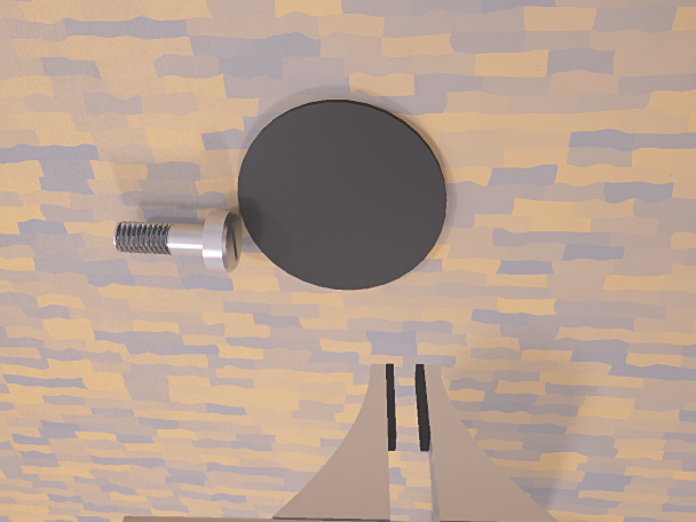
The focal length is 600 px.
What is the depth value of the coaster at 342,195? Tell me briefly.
11.2 inches, roughly.
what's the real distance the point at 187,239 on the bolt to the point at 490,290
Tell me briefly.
It comes to 6.1 inches.
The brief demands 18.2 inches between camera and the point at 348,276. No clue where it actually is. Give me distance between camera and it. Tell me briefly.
The camera is 12.2 inches from the point at 348,276.
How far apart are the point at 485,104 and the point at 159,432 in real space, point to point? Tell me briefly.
Approximately 11.7 inches.
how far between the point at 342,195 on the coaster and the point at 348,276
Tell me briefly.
I'd say 1.8 inches.
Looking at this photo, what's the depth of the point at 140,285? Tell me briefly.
About 13.2 inches from the camera.
